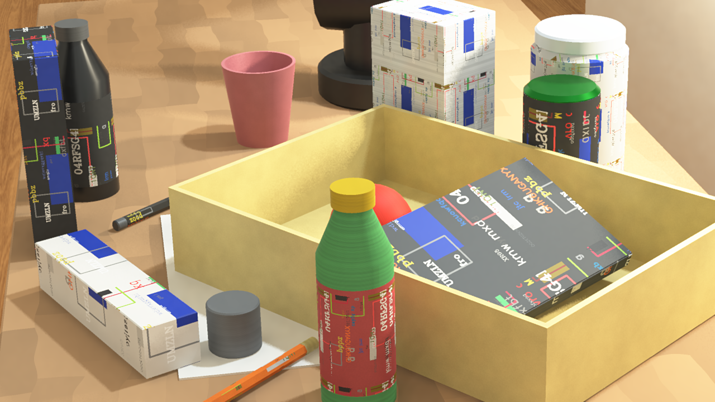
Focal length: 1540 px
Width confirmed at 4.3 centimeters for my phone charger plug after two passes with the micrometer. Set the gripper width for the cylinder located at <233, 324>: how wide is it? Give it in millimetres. About 39 mm
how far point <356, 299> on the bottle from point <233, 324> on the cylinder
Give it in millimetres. About 136 mm
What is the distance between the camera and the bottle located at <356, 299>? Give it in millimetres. About 1027 mm
